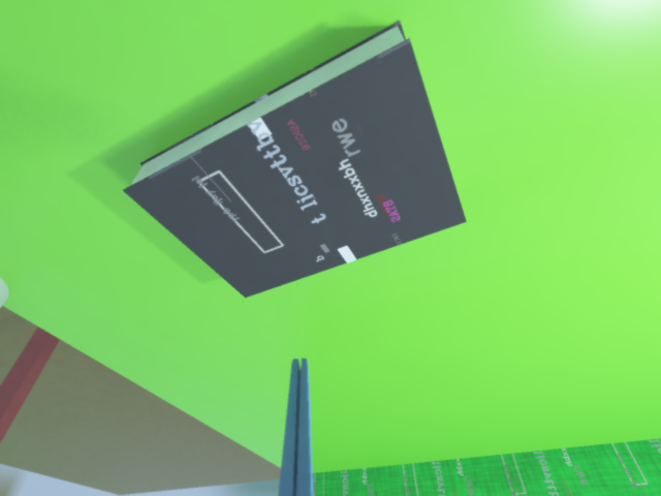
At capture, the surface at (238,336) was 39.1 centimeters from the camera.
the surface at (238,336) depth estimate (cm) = 39.1
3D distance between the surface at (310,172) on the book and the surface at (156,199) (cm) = 9.7
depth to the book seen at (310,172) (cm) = 20.6
